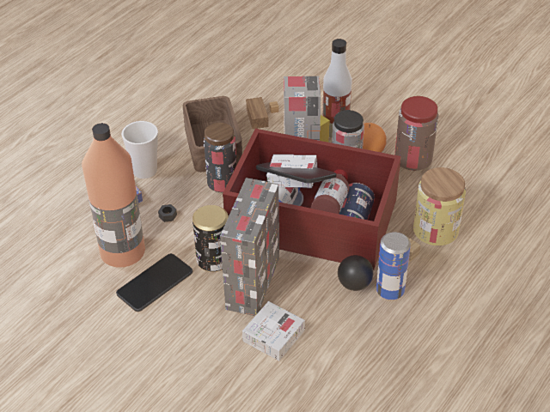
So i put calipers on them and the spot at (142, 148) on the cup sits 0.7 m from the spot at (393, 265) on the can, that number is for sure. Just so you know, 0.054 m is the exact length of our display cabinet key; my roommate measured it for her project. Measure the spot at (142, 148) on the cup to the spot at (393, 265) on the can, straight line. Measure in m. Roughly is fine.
0.7 m
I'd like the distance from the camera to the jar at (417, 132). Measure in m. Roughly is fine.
2.4 m
